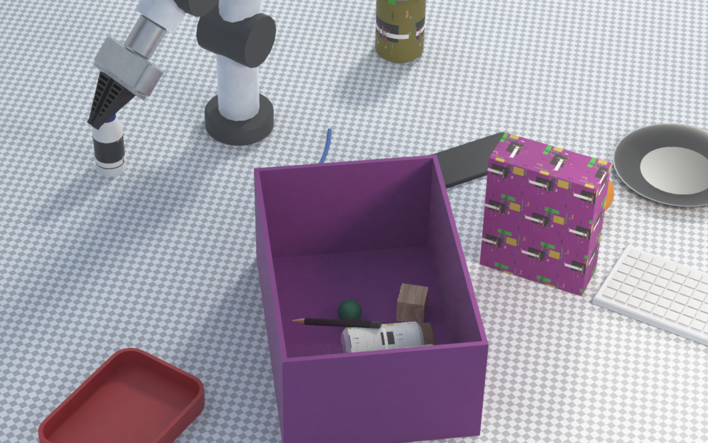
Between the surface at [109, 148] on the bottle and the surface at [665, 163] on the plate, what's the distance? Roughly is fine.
Approximately 3 feet.
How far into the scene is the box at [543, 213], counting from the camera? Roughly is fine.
Approximately 8 feet.
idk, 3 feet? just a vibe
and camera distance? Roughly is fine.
Approximately 8 feet.
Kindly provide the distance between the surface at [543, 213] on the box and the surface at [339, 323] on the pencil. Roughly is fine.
Approximately 1 foot.
